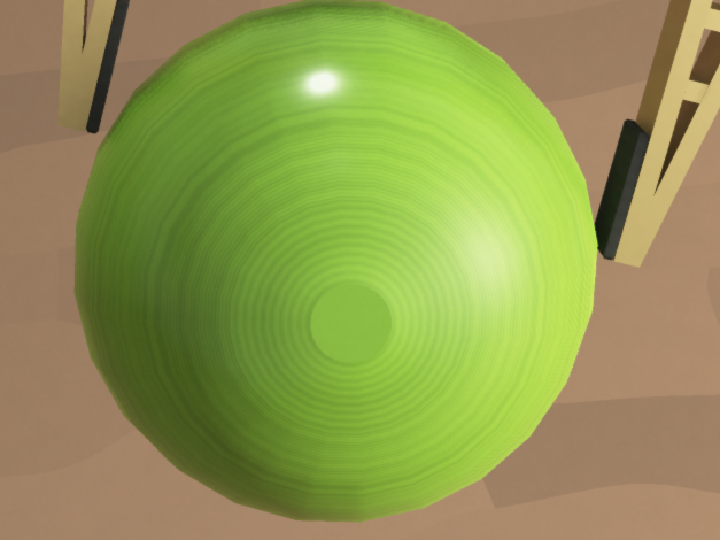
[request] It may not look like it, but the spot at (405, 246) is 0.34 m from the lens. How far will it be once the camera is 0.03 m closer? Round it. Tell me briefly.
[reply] It works out to 0.31 m.
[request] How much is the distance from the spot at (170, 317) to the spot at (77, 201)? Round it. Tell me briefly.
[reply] Straight-line distance, the spot at (170, 317) to the spot at (77, 201): 0.36 m.
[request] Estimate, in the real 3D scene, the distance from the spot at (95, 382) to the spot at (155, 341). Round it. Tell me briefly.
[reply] The Euclidean distance from the spot at (95, 382) to the spot at (155, 341) measures 0.31 m.
